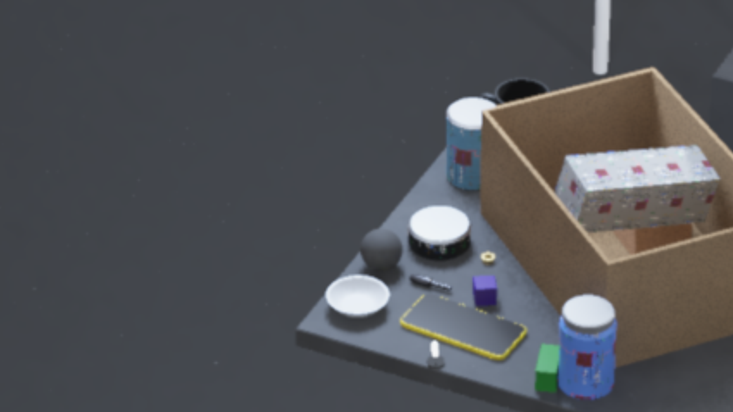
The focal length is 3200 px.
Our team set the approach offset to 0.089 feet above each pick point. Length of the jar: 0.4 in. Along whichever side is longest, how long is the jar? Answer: 0.4 in can't be right. It looks like about 0.4 feet.
